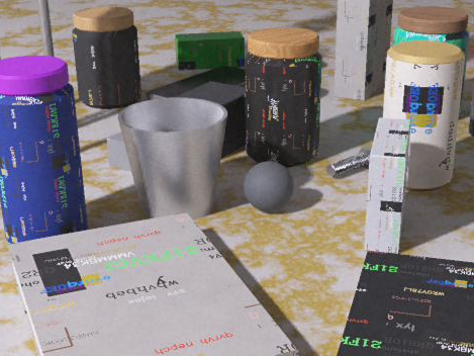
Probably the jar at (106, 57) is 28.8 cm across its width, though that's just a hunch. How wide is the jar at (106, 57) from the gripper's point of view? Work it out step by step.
Depth ≈ 95.8 cm
Edges: (75, 60), (137, 55)
Apparent span = √((137 − 75)² + (60 − 55)²) = 62 px
Focal length ≈ 840 px
Physical span = depth × apparent span ÷ focal length = 95.8 × 62 ÷ 840 = 7.1 cm
